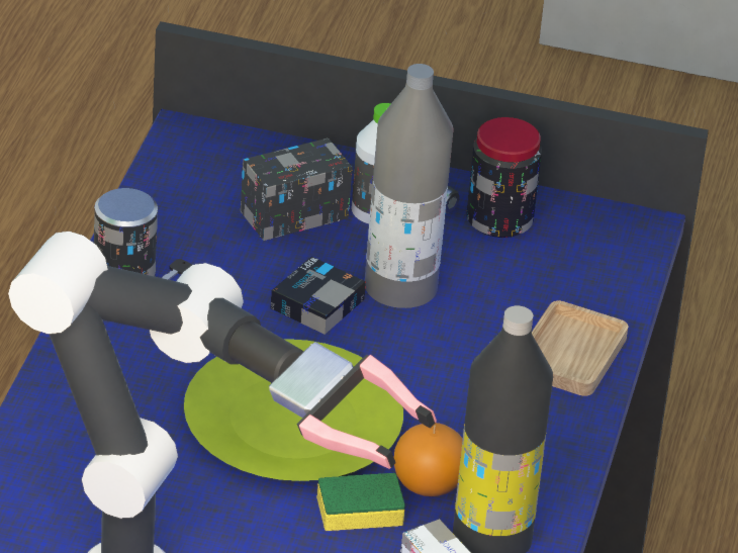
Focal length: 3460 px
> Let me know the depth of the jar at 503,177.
About 4.18 meters
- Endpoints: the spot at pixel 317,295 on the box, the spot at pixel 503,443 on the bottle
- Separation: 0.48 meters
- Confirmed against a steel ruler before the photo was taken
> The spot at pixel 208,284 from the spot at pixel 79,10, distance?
About 2.14 meters
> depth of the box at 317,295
About 4.06 meters
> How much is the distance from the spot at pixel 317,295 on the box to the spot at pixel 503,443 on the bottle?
0.48 meters
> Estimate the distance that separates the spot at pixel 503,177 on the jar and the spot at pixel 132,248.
About 0.46 meters
